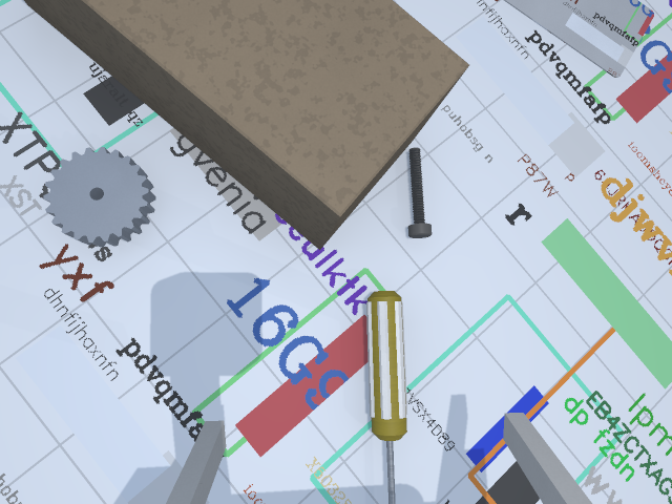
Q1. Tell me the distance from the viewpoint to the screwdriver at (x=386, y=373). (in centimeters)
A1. Around 19.7 cm.

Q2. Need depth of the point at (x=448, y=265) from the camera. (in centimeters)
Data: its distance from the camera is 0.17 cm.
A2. 0.17 cm can't be right. It looks like about 22.7 cm.

